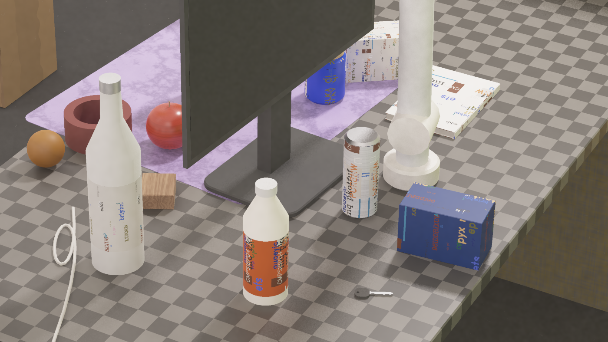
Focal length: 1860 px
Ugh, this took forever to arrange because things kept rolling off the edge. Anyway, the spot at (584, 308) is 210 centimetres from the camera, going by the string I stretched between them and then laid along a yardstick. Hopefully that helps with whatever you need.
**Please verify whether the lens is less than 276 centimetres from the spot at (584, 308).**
Yes.

